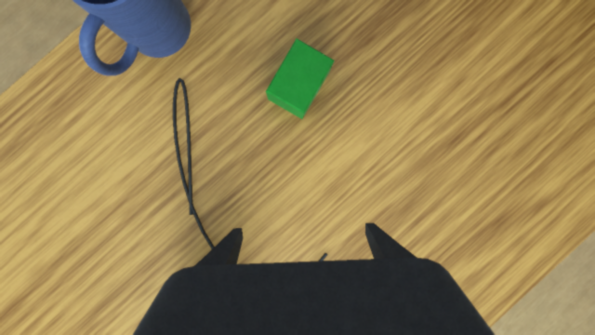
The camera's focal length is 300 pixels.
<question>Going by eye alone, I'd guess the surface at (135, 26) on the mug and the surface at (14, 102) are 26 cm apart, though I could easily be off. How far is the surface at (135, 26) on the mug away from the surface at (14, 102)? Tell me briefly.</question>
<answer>Roughly 17 cm.</answer>
